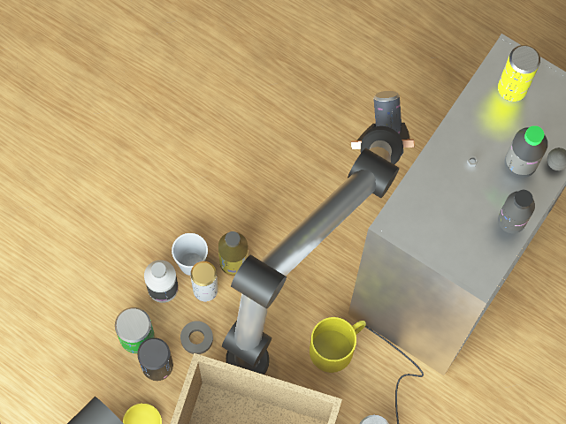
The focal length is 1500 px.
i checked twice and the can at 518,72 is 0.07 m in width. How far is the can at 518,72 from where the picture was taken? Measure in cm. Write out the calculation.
Physical span: about 7.0 cm (from the question)
Endpoints: (505, 67), (532, 79)
Span in the image = sqrt((532 - 505)^2 + (79 - 67)^2) = 30 px
Distance = focal length * physical span / span in the image = 1500 * 7.0 / 30 = 350.0 cm
